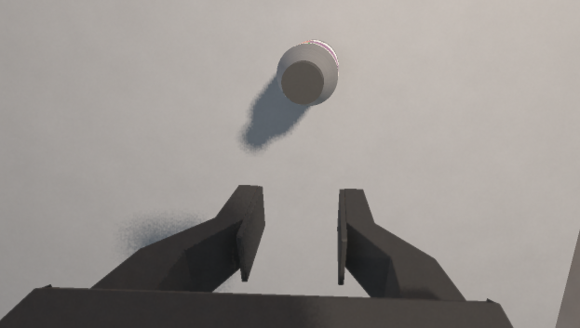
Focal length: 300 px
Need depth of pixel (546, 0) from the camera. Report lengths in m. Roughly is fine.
Roughly 0.25 meters
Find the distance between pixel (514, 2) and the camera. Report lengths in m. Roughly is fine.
Roughly 0.25 meters
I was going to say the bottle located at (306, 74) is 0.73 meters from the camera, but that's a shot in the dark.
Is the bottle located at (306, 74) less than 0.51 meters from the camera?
Yes
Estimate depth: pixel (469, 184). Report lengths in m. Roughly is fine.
Roughly 0.34 meters
